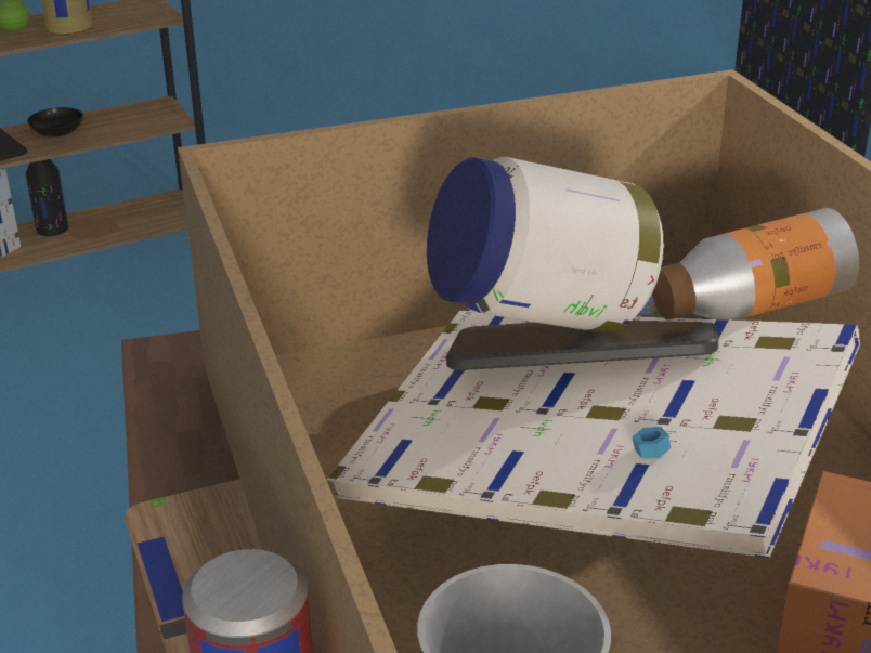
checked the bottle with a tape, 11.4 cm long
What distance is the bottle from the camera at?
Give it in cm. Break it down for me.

Real size = 11.4 cm (from the question)
Edge pixels: (652, 296), (856, 244)
Size in pixels = √((856 - 652)² + (296 - 244)²) = 211 px
Focal length ≈ 1330 px
Depth = focal length × real size / size in pixels = 1330 × 11.4 / 211 = 71.9 cm
